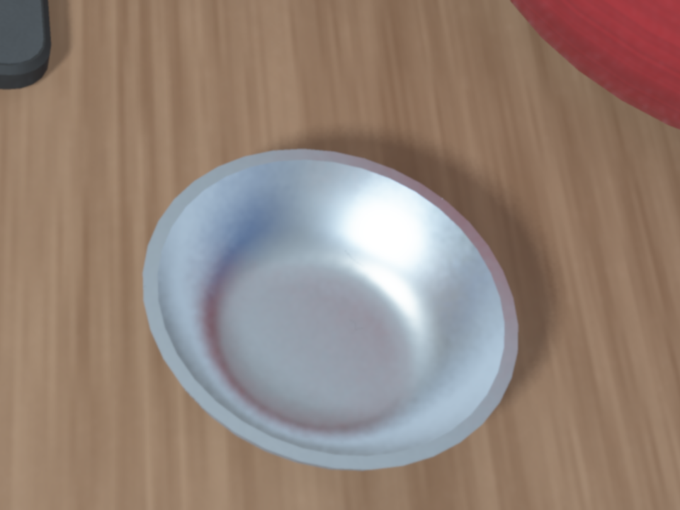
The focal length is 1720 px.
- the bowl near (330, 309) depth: 0.372 meters
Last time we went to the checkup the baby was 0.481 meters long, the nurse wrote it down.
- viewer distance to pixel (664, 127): 0.436 meters
